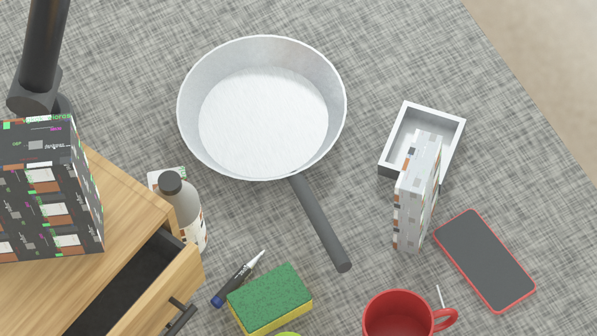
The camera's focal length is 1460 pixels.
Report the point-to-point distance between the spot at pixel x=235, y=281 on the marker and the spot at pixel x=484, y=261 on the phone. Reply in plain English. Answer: In the real scene, the spot at pixel x=235, y=281 on the marker and the spot at pixel x=484, y=261 on the phone are separated by 0.33 m, point to point.
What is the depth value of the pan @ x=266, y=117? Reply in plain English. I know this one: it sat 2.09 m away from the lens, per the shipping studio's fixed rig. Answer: Measured from the camera, the pan @ x=266, y=117 is 2.09 m away.
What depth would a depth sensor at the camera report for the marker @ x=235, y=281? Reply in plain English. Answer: The depth at the marker @ x=235, y=281 is 1.95 m.
